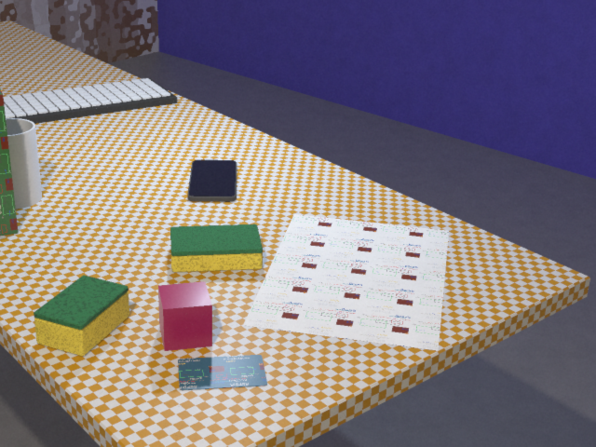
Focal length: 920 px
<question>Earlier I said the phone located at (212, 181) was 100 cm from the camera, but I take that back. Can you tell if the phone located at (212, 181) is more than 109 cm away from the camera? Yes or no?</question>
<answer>Yes</answer>
